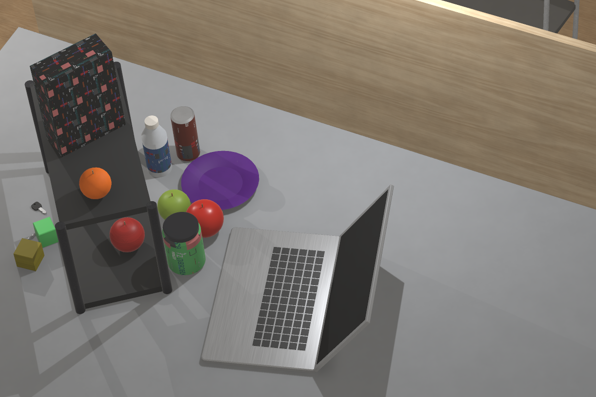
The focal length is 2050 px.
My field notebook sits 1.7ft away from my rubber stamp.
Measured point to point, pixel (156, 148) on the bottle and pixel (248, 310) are 1.5ft apart.
